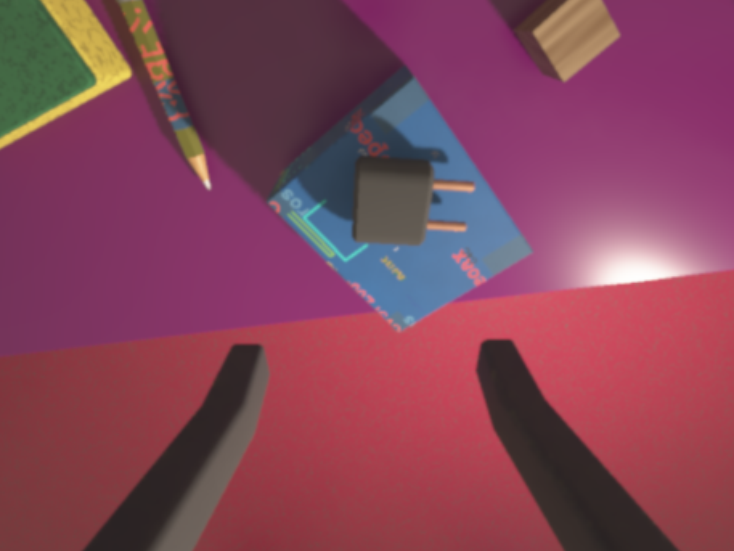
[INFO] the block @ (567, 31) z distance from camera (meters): 0.166
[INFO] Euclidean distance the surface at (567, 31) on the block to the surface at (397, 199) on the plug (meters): 0.1
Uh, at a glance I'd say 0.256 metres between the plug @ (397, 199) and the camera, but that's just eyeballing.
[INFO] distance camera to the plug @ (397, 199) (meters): 0.167
